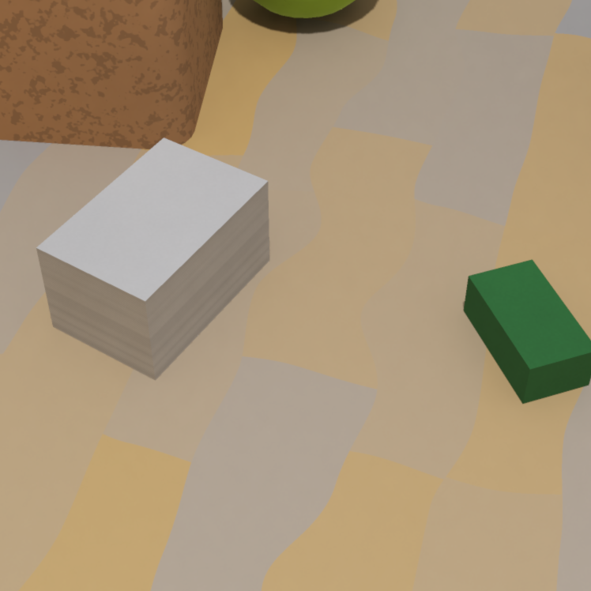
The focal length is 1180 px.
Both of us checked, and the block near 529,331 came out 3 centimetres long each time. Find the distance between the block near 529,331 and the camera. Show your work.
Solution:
True span = 3.0 cm (given)
Edges: (492, 269), (568, 390)
Span in the image = √((568 - 492)² + (390 - 269)²) = 143 px
Distance = focal length × true span / span in the image = 1180 × 3.0 / 143 = 24.8 cm
